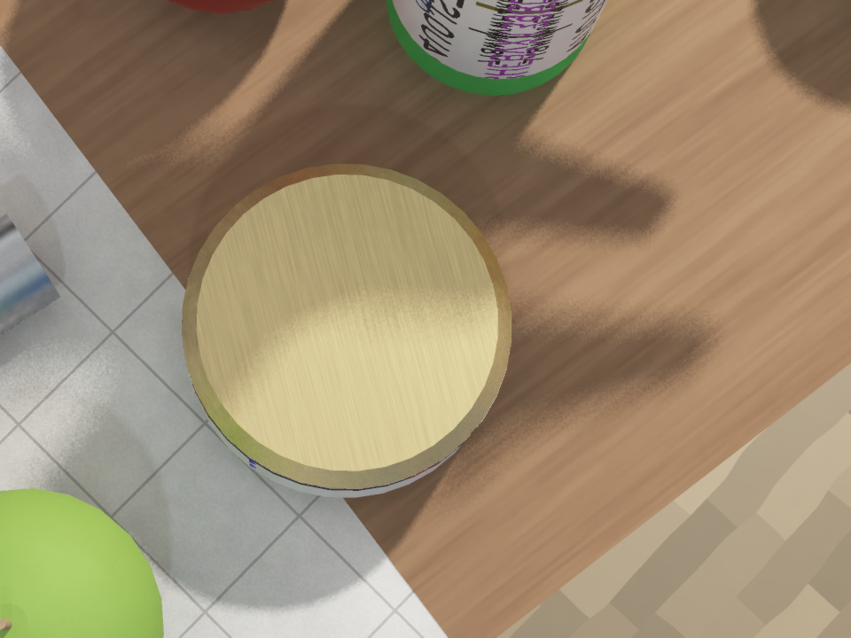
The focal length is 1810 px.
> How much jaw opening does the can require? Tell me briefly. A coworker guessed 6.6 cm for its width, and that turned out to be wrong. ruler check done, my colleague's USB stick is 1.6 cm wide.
Around 8.4 cm, I'd say.
